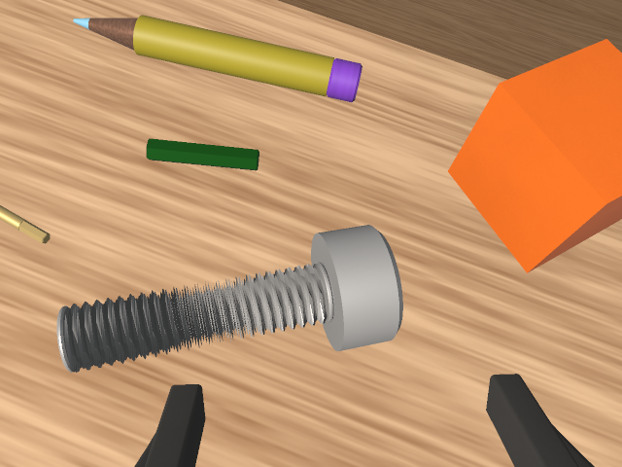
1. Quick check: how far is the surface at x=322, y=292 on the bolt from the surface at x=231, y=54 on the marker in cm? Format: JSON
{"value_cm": 11.3}
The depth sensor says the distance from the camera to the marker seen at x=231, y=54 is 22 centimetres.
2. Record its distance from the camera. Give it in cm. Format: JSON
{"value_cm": 22}
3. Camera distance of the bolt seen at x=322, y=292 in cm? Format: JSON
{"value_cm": 16.3}
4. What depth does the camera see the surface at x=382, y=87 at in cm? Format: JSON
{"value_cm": 24}
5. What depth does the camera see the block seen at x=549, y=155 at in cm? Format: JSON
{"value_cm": 17}
